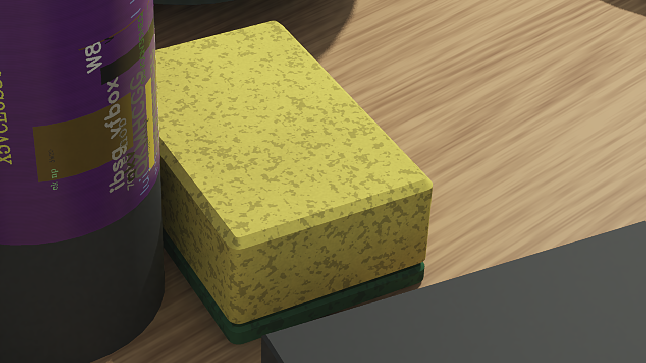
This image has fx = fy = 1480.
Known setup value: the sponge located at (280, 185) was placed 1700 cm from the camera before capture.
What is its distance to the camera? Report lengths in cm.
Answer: About 36.3 cm, going by the photo. Is 1700 cm a typo?
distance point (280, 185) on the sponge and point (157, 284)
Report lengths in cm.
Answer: 4 cm
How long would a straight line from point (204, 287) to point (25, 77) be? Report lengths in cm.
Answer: 8.9 cm
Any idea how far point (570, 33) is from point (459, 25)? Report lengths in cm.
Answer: 3.6 cm
